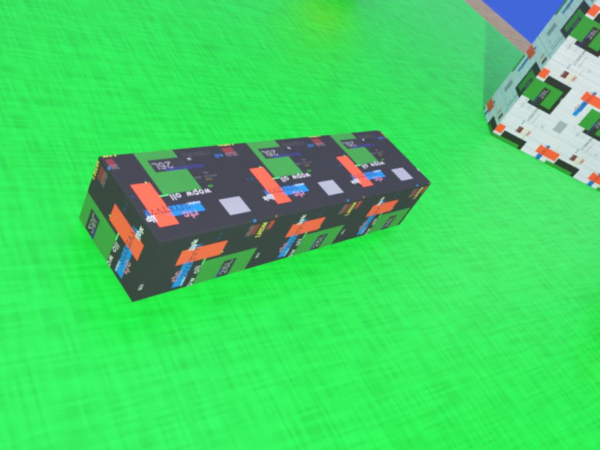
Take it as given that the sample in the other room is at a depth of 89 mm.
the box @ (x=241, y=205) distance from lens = 265 mm
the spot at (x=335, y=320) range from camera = 296 mm
